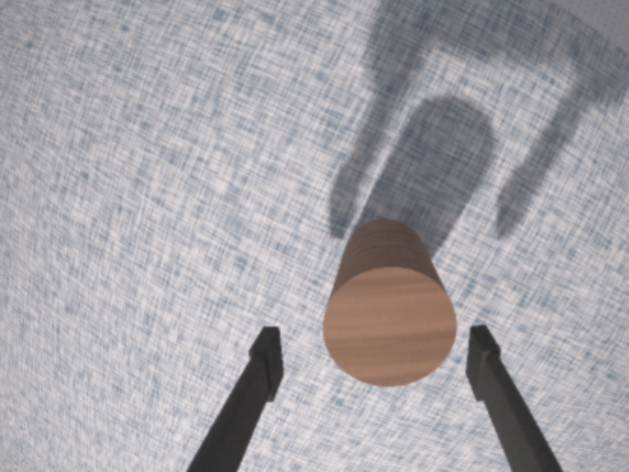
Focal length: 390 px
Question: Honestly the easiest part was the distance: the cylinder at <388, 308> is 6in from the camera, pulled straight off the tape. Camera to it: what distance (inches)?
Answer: 6in

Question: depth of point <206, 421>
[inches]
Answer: 12.4in

